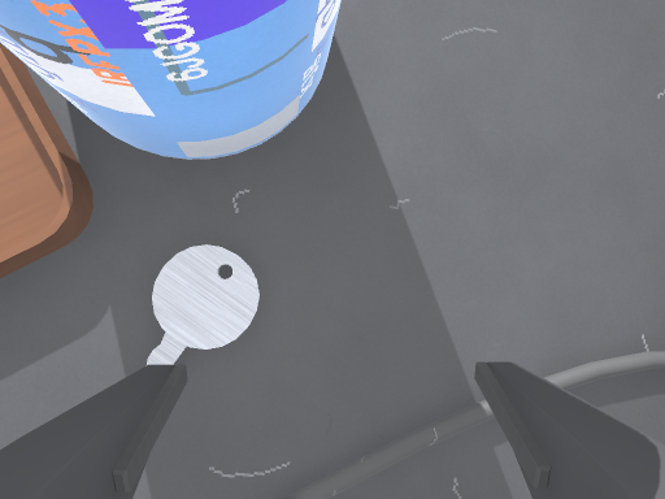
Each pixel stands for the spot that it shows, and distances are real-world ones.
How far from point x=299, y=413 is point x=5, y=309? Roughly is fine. 8 cm
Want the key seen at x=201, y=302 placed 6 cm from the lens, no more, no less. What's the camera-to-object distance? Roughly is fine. 12 cm
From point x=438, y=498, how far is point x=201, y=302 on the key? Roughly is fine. 9 cm
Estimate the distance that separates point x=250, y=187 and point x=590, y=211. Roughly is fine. 10 cm
